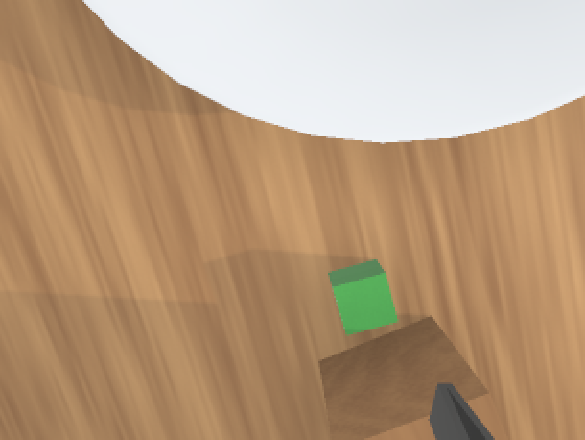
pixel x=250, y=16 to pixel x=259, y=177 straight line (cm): 4.9
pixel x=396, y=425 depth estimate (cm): 14.5
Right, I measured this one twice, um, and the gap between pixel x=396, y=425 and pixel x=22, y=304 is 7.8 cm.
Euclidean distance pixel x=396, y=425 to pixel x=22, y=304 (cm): 7.8
